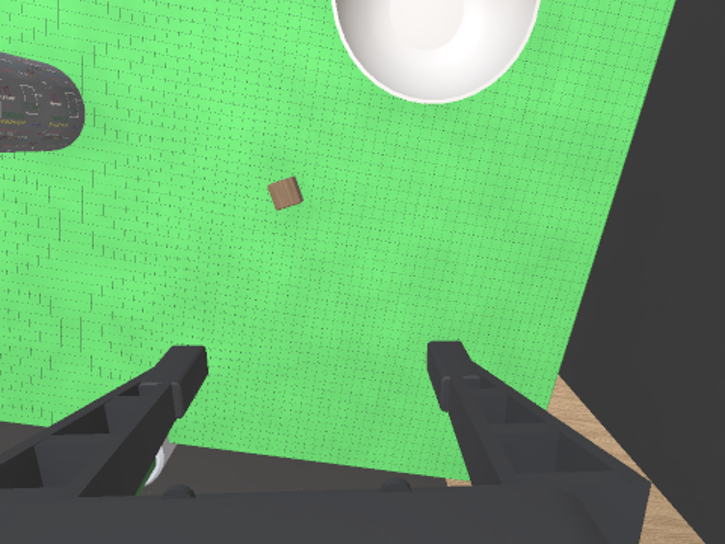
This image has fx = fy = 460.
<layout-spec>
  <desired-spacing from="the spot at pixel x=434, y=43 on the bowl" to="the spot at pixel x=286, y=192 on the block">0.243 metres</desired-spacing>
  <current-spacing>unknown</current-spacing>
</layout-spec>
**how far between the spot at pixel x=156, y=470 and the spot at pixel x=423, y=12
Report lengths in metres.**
~0.519 metres

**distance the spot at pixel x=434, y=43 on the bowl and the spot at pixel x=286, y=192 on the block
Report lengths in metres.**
~0.182 metres

